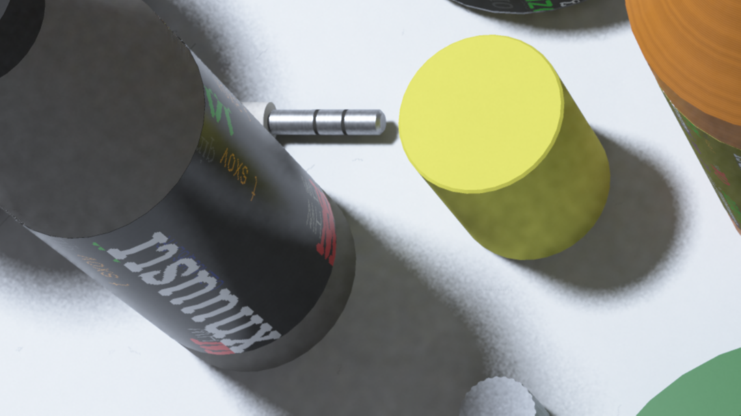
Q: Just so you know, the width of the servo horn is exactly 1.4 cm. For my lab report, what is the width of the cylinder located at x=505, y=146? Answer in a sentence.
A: Measured across, the cylinder located at x=505, y=146 comes to 3.7 cm.
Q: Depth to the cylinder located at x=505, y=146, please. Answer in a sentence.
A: The camera sees the cylinder located at x=505, y=146 at a depth of 52.4 cm.
